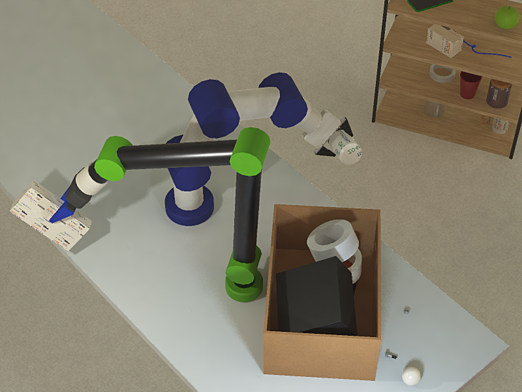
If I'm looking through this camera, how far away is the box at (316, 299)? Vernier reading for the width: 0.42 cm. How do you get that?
0.42 cm can't be right, so I'll go by the picture.
True span: about 17.5 cm
Opposite edges: (277, 299), (353, 295)
Span in the image = sqrt((353 - 277)^2 + (299 - 295)^2) = 76 px
Focal length: about 1070 px
Distance = focal length * true span / span in the image = 1070 * 17.5 / 76 = 246.4 cm
